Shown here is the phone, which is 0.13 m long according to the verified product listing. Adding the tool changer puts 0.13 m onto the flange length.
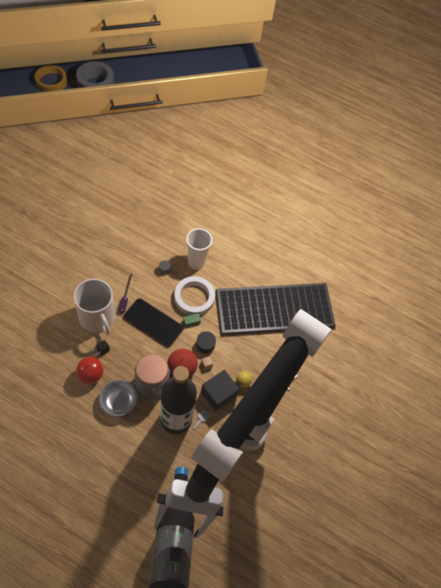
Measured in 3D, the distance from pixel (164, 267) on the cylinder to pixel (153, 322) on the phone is 0.14 m.
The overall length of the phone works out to 0.13 m.
